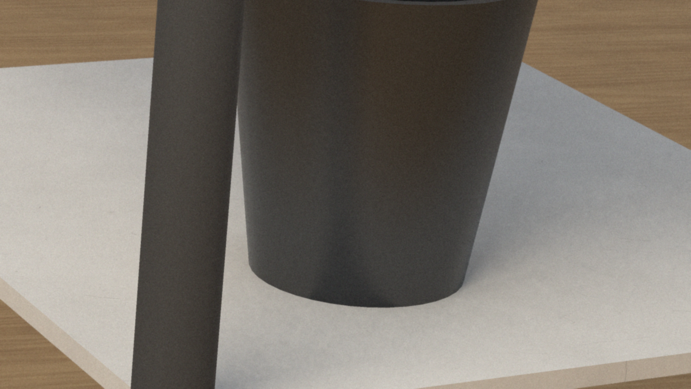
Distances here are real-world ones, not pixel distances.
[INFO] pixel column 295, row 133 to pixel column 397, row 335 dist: 2.2 in
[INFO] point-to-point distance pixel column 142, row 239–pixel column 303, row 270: 4.1 in
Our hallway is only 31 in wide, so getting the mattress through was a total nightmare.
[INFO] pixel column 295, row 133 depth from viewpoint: 30.3 in
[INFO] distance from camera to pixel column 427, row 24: 29.6 in
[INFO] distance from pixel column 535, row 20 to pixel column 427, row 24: 57.1 in
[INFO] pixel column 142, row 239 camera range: 27.1 in
